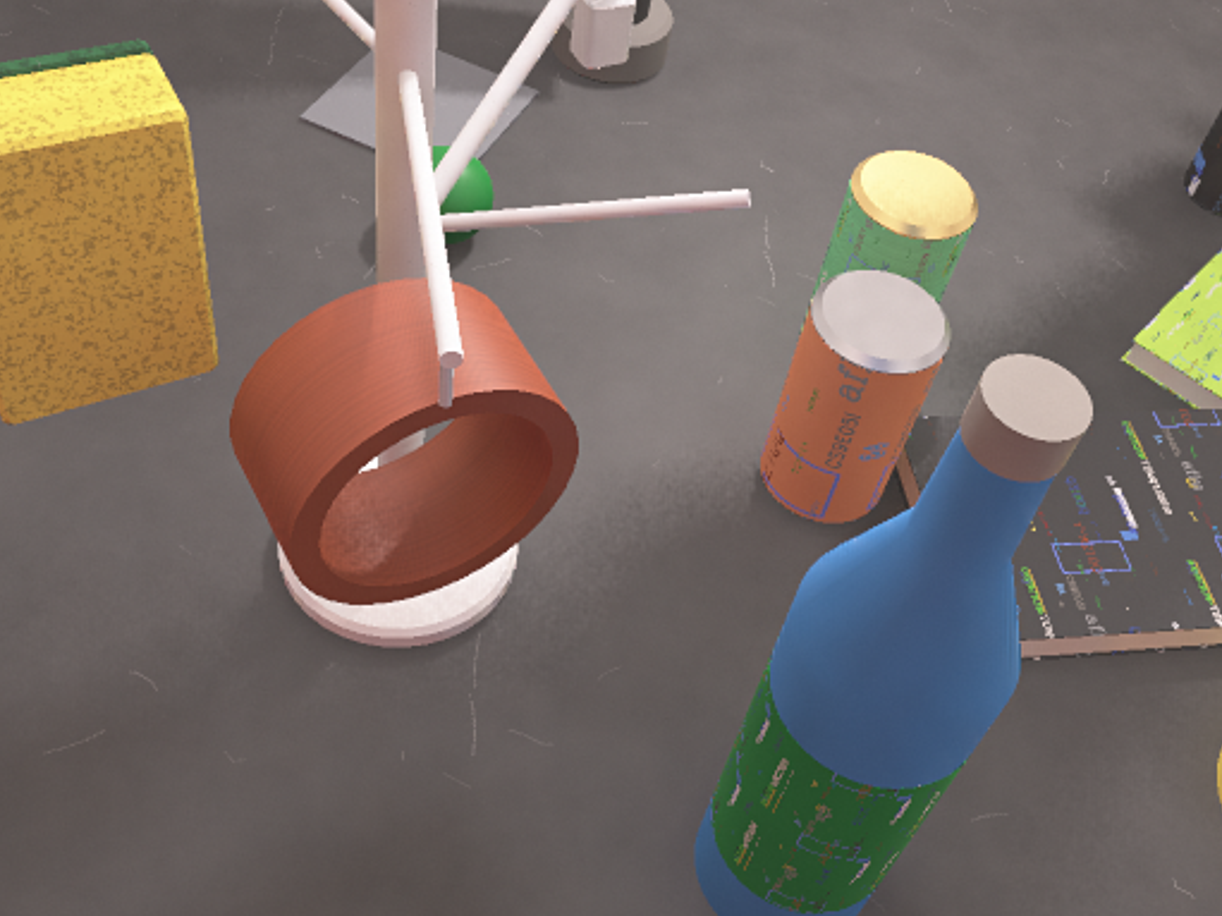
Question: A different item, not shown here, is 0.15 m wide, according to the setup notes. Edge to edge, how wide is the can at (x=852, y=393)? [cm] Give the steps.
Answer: Depth ≈ 65.2 cm
Opposite edges: (787, 375), (914, 418)
Size in the image = sqrt((914 - 787)^2 + (418 - 375)^2) = 134 px
Focal length ≈ 1380 px
True size = depth * size in the image / focal length = 65.2 * 134 / 1380 = 6.3 cm
